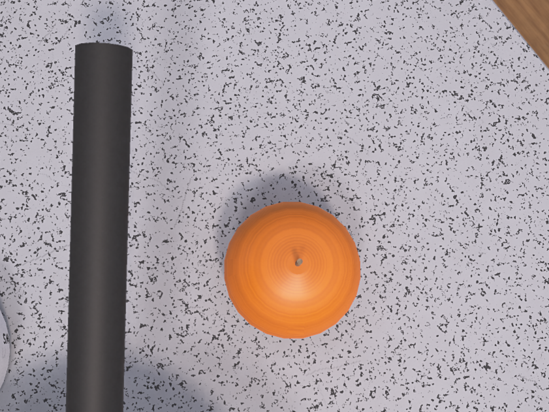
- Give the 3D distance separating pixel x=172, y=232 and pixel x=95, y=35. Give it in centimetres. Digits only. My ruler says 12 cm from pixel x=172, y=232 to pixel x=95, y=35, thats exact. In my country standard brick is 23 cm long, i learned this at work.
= 12
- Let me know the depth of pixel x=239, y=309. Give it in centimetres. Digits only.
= 33.3
